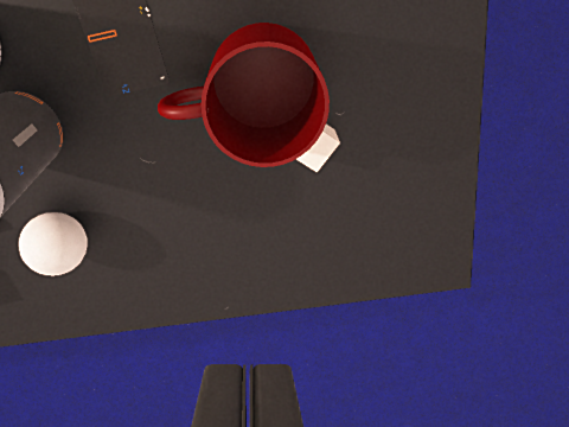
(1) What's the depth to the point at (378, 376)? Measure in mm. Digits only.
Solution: 1730
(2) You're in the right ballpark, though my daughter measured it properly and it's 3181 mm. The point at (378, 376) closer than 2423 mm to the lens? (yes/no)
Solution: No
